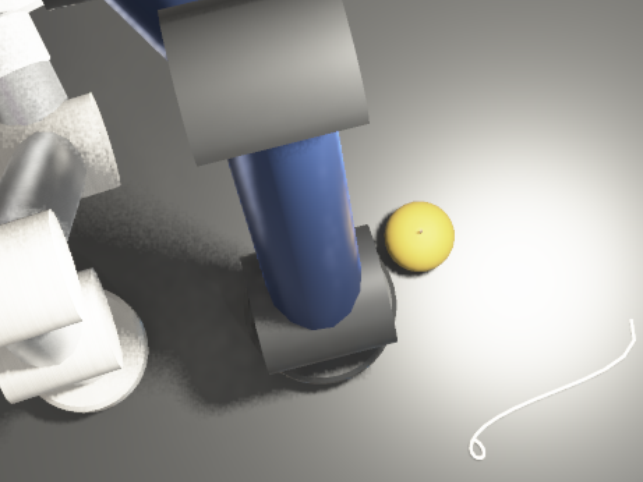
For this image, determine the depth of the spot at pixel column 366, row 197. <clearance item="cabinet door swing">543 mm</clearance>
1552 mm

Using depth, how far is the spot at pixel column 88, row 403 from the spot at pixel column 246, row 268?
192 mm

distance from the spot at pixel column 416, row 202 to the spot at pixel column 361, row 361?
141 mm

